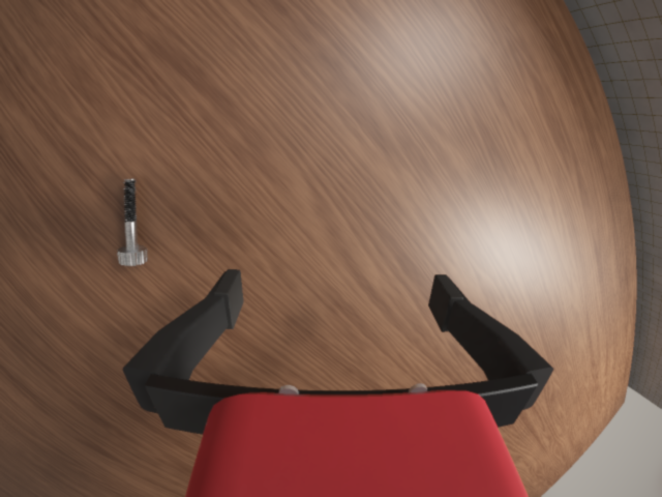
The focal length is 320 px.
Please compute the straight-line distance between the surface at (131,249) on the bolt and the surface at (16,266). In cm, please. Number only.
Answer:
11.2
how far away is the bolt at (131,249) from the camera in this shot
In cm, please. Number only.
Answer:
15.9
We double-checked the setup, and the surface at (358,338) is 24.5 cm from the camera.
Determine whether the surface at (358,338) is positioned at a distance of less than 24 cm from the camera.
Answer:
no
